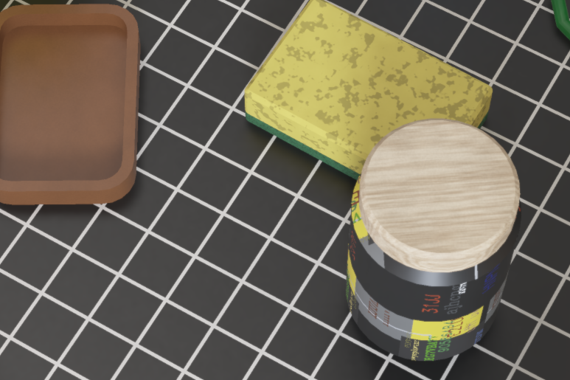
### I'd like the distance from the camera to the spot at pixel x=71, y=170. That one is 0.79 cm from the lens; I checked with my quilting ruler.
About 0.79 metres, going by the photo. Is 0.79 cm a typo?

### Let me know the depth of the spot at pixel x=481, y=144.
Around 0.682 metres

